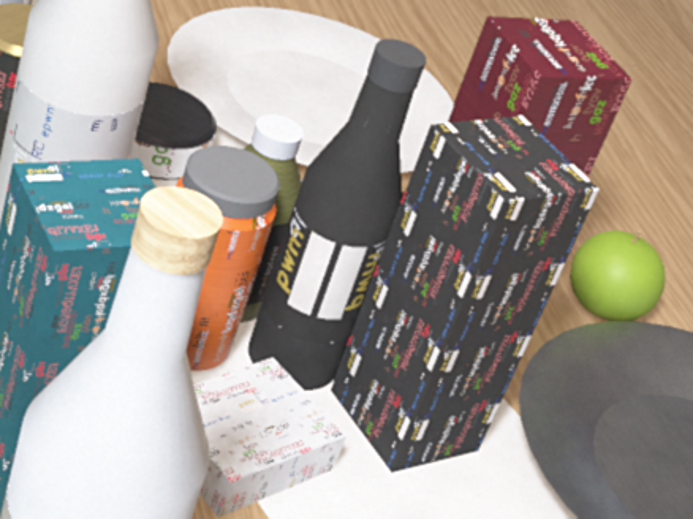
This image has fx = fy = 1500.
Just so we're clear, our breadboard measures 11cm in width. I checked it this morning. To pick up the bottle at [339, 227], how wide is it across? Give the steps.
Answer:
Depth ≈ 88.2 cm
Edge pixels: (298, 194), (390, 229)
Apparent size = √((390 − 298)² + (229 − 194)²) = 98 px
Actual size = depth × apparent size ÷ focal length = 88.2 × 98 ÷ 1500 = 5.8 cm
